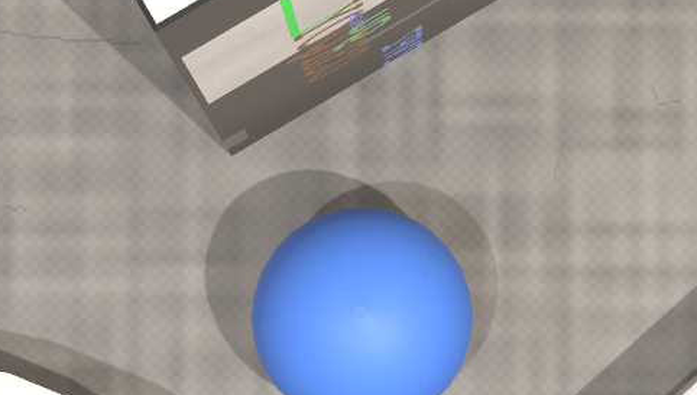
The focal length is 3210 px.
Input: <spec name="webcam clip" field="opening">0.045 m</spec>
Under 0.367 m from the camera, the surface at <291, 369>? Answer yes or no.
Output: No.
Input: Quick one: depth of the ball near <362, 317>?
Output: 0.558 m.
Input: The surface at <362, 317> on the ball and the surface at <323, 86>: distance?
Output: 0.046 m.
